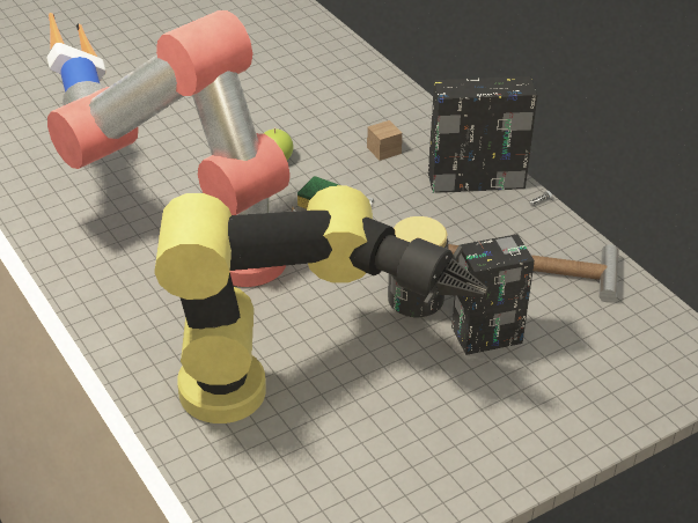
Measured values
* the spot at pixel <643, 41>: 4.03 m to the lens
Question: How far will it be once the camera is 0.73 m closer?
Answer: 3.3 m.

